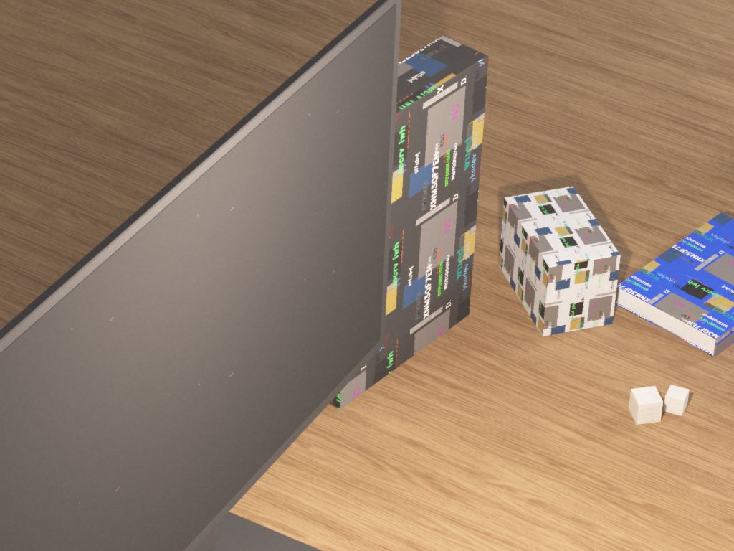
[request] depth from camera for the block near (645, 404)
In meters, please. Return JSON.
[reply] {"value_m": 2.23}
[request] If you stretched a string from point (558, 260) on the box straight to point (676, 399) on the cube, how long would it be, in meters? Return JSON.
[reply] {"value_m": 0.17}
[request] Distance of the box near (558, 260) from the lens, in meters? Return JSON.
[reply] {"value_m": 2.3}
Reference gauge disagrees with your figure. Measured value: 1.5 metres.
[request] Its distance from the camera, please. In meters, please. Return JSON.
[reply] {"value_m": 1.5}
